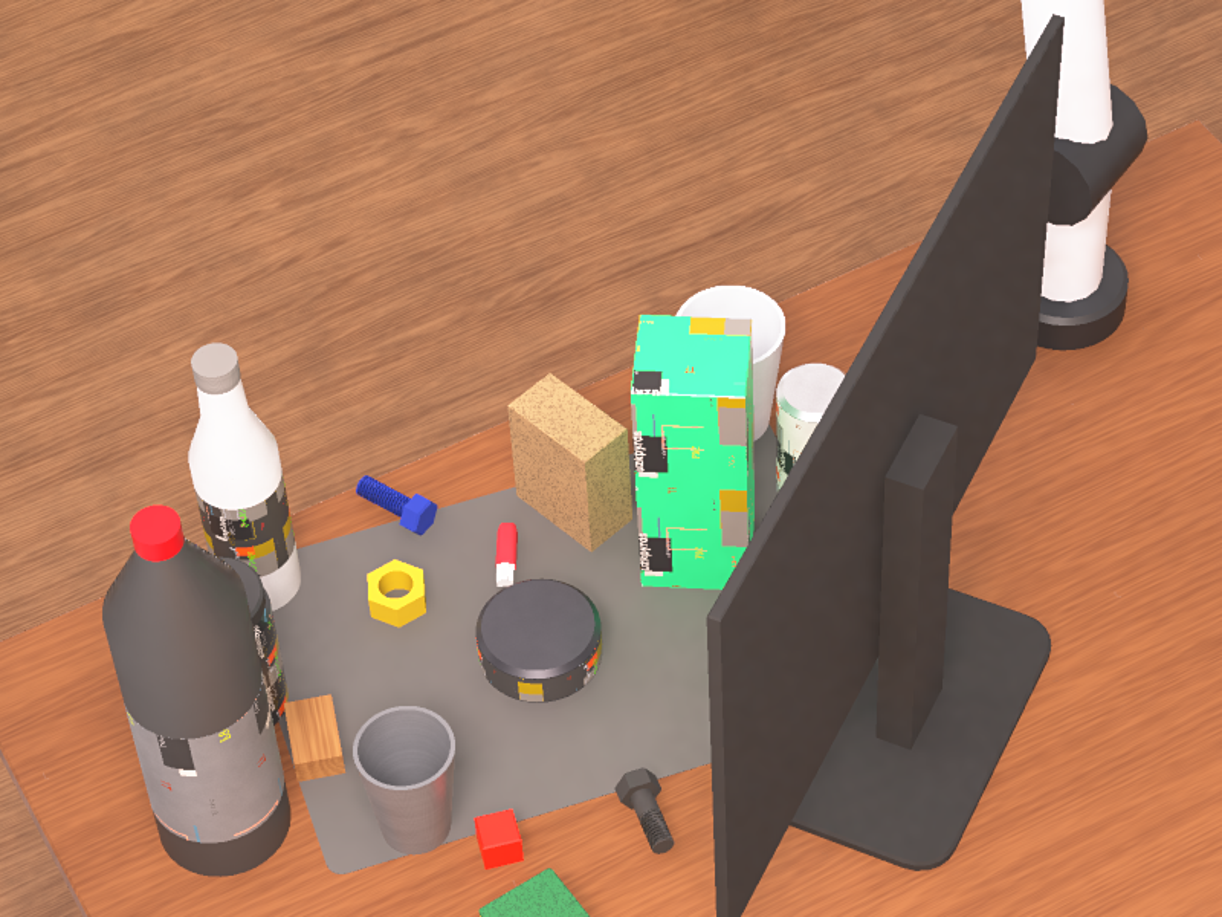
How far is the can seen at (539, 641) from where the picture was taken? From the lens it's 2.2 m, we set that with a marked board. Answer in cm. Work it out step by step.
Depth = 220.0 cm, as given
Answer: 220.0 cm
